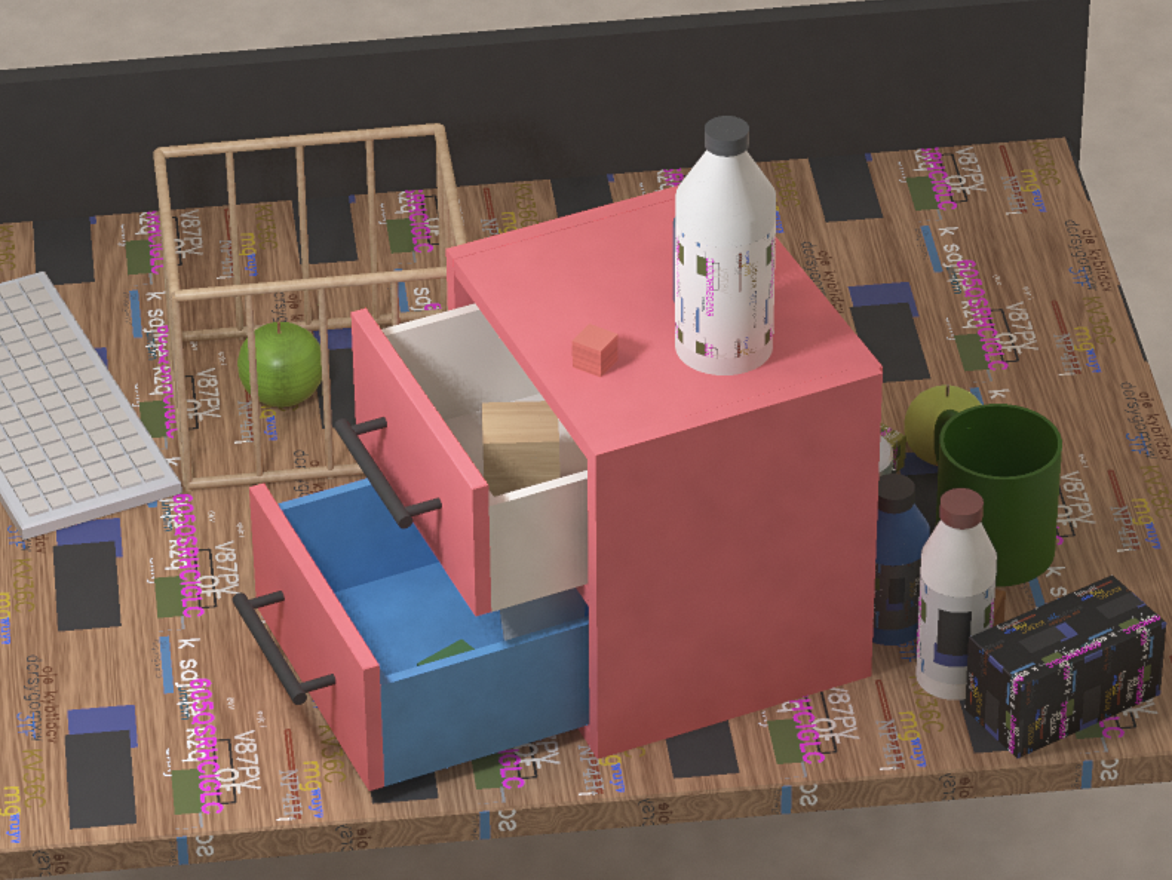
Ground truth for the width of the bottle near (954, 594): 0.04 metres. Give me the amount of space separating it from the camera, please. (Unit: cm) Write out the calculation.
Physical size = 4.0 cm, as given
Edge pixels: (921, 592), (993, 596)
Size in the image = sqrt((993 - 921)**2 + (596 - 592)**2) = 72 px
Focal length ~ 4930 px
Depth = focal length * physical size / size in the image = 4930 * 4.0 / 72 = 273.9 cm
